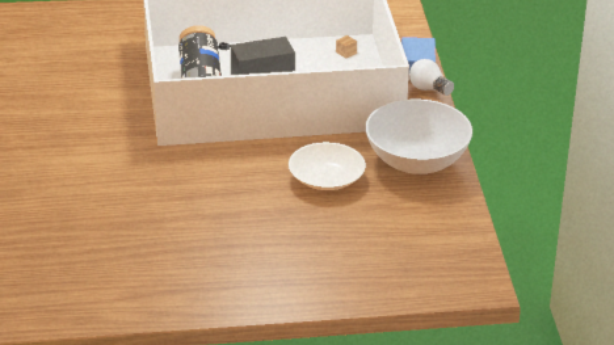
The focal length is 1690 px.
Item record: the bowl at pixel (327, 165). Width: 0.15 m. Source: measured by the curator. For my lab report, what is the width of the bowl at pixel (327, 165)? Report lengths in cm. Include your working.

Actual size = 15.0 cm (as stated)
So the width is 15.0 cm.
